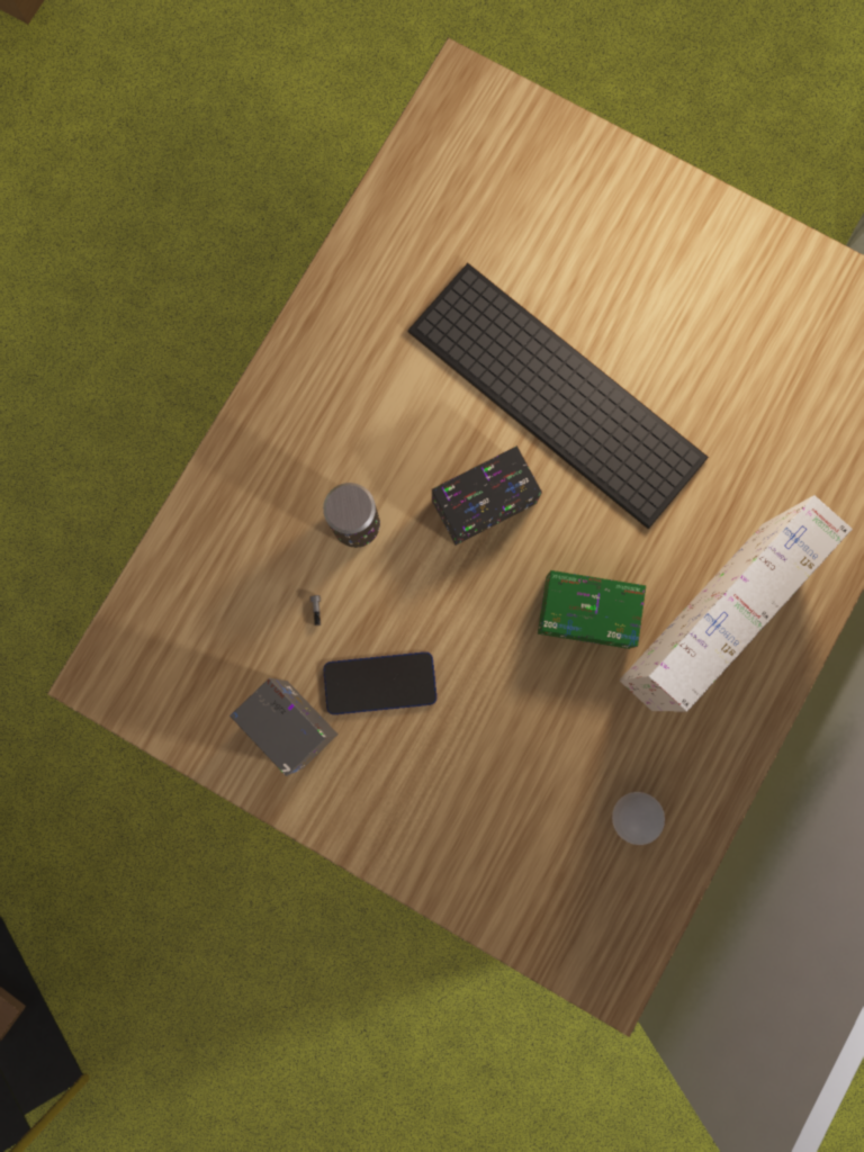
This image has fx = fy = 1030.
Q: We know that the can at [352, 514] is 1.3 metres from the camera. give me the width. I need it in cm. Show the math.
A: Depth = 130.0 cm (your figure)
Endpoints: (330, 526), (373, 504)
Size in pixels = sqrt((373 - 330)^2 + (526 - 504)^2) = 48 px
Physical size = depth * size in pixels / focal length = 130.0 * 48 / 1030 = 6.1 cm
